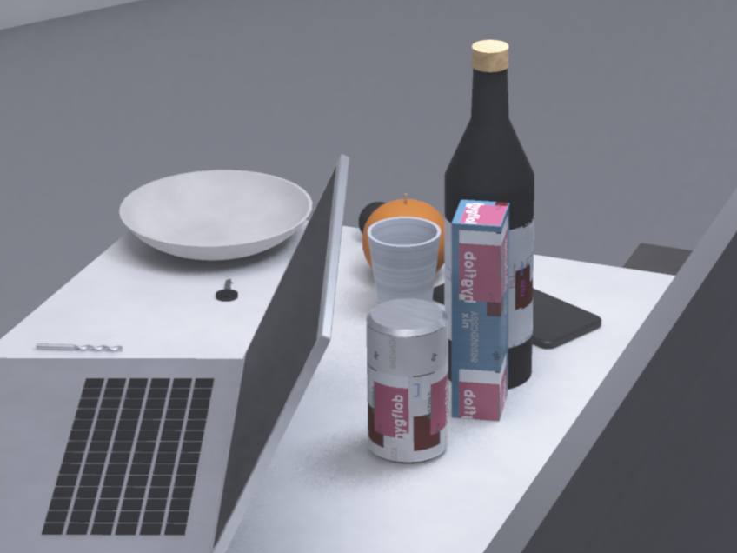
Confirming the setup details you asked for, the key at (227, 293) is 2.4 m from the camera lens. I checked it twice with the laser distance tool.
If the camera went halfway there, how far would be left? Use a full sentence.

Going by the figure you gave, it's 1.2 m.

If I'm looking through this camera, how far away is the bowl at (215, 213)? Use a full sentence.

The bowl at (215, 213) sits 2.56 m from the camera.

